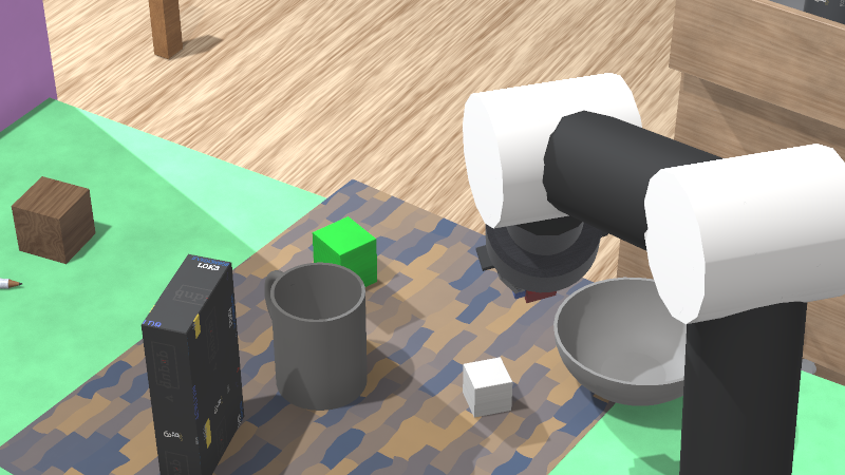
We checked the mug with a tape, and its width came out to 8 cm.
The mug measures 8 cm across.
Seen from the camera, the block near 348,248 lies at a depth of 162 cm.
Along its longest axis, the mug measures 13 cm.
